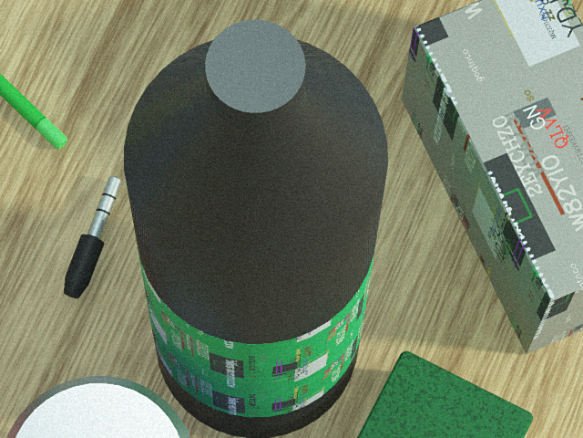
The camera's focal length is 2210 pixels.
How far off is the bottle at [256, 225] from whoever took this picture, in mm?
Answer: Approx. 702 millimetres.
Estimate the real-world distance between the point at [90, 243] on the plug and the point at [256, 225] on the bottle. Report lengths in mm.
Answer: Approx. 265 millimetres.
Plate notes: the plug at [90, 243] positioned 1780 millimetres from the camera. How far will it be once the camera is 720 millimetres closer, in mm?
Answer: 1060 millimetres.
